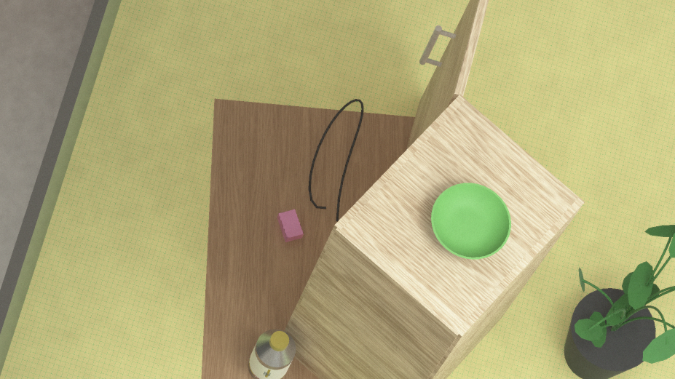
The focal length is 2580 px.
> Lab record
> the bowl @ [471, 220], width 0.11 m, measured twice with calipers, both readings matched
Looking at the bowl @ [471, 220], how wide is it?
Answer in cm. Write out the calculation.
Actual size = 11.0 cm (given)
There's nothing to calculate: the width is 11.0 cm.
